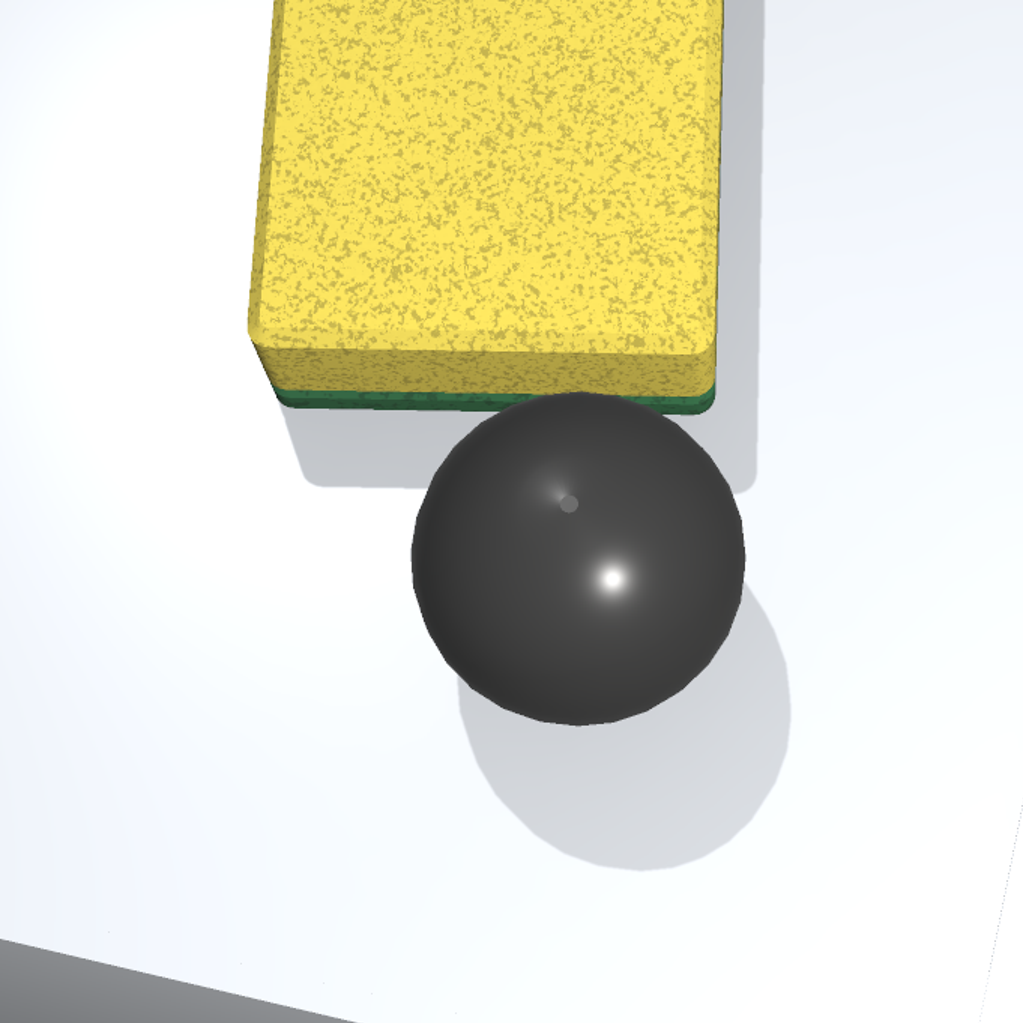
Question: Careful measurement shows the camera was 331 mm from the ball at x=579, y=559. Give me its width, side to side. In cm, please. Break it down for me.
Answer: Depth = 33.1 cm (from the question)
Endpoints: (412, 558), (744, 558)
Size in pixels = 744 − 412 = 332 px
Focal length ≈ 2640 px
Real size = depth × size in pixels ÷ focal length = 33.1 × 332 ÷ 2640 = 4.2 cm
